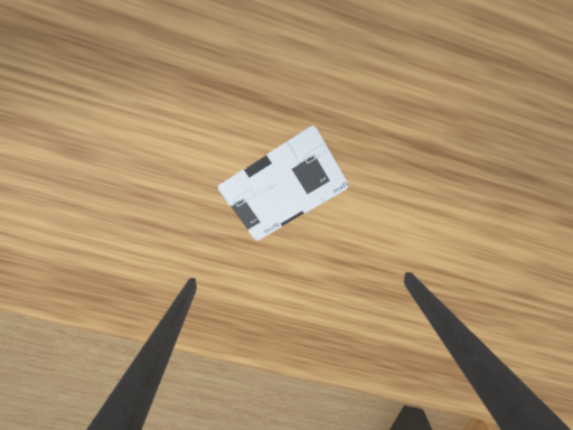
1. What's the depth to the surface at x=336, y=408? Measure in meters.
1.459 m
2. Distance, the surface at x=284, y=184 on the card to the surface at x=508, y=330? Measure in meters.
0.247 m
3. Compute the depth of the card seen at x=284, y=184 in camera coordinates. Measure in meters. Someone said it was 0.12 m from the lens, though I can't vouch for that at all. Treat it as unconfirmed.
0.235 m
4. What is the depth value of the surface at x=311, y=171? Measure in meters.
0.231 m
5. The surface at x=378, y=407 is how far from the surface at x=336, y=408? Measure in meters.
0.2 m
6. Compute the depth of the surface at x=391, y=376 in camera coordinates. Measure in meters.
0.303 m
